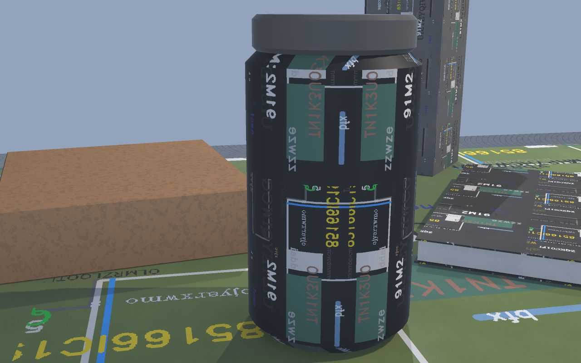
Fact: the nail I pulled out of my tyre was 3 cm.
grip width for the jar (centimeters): 7
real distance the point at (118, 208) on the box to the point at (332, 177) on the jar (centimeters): 15
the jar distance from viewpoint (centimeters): 25
